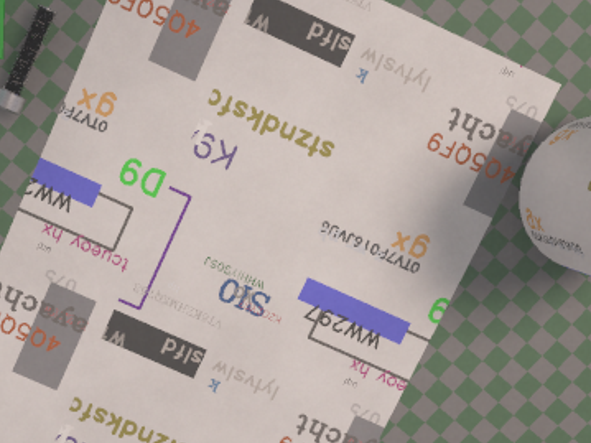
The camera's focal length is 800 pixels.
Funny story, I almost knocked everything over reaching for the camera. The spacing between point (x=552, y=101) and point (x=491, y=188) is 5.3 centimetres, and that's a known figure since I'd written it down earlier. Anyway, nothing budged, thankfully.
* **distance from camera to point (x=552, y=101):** 44.3 centimetres
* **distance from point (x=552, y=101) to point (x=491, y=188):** 5.3 centimetres
